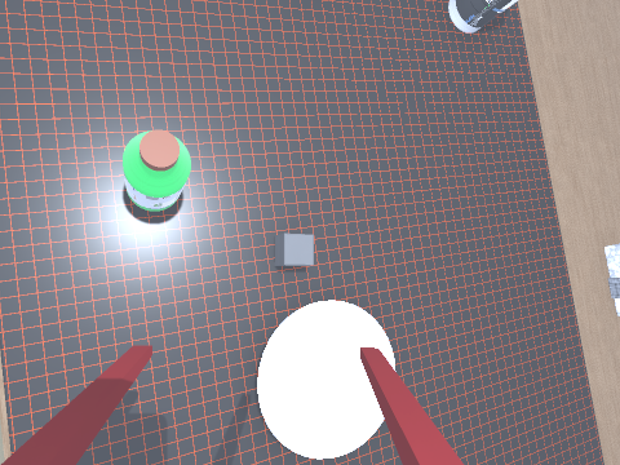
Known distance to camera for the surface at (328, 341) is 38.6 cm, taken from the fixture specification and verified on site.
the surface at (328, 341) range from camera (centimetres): 38.6
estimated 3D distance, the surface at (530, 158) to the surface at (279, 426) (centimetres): 43.8
